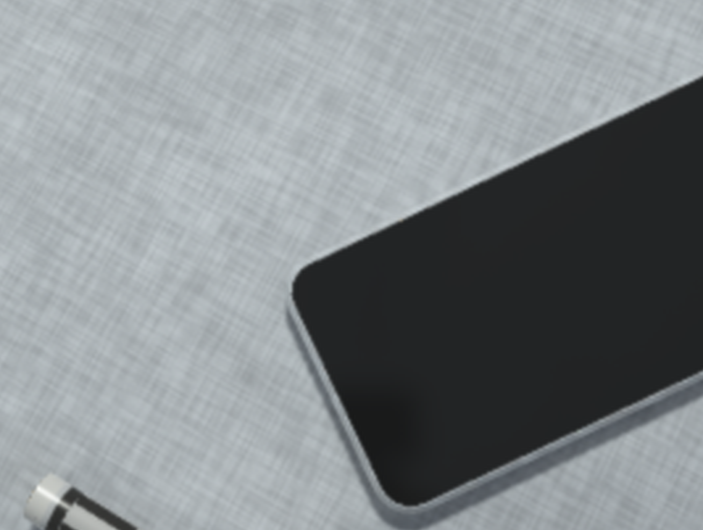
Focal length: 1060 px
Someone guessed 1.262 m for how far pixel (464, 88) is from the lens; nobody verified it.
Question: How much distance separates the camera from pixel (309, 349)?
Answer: 0.308 m

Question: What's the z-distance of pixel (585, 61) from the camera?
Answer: 0.326 m

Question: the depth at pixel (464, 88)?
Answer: 0.325 m

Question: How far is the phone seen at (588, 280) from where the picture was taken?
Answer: 0.309 m

